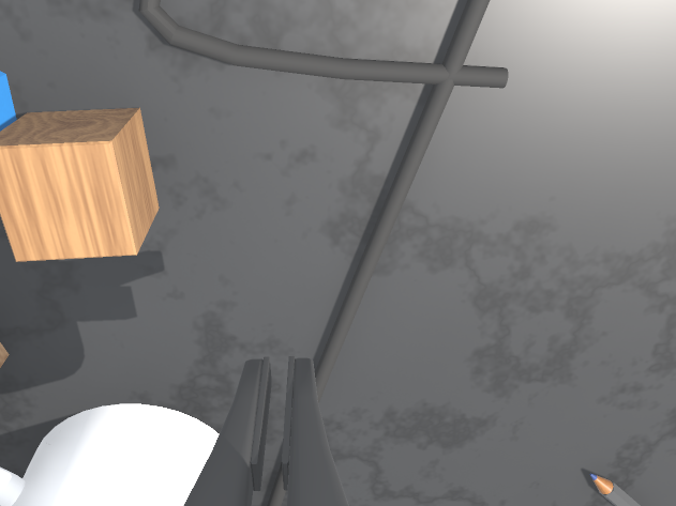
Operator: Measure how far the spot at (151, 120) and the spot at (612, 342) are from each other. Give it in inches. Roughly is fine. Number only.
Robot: 7
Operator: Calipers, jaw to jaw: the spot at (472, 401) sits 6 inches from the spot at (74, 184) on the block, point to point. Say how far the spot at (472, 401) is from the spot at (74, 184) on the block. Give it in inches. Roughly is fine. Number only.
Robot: 6
